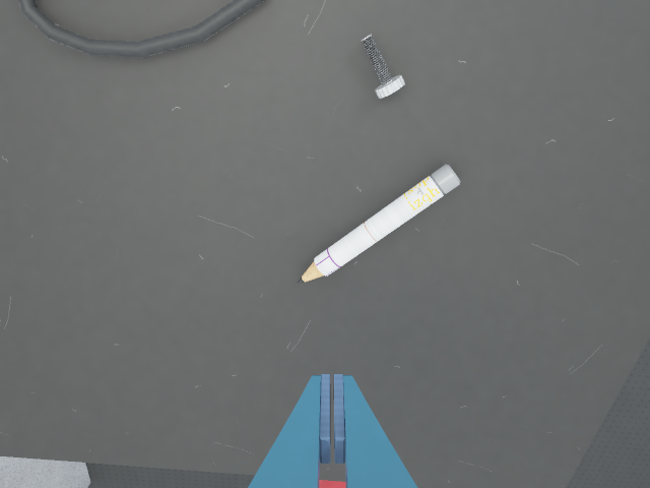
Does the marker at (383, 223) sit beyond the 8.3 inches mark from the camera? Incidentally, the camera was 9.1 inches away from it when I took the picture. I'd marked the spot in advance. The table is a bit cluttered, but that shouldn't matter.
Yes.
